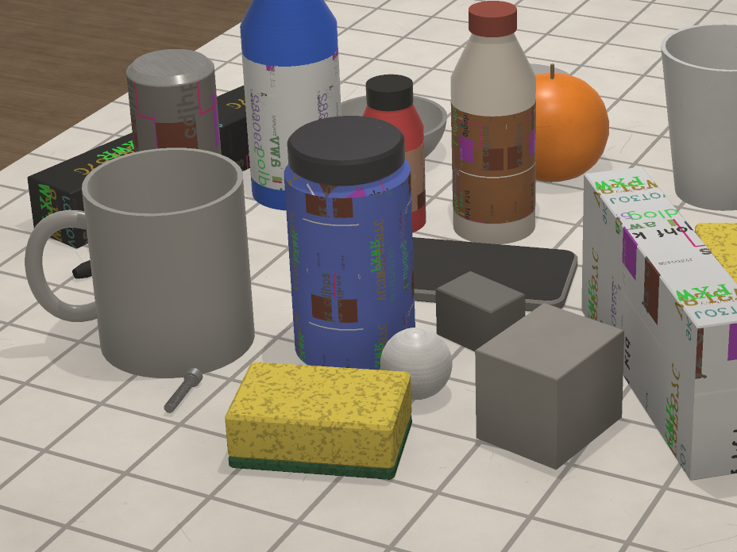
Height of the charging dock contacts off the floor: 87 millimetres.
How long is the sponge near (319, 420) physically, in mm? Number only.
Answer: 99
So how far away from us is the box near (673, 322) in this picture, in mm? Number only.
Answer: 970
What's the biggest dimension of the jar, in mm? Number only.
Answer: 140
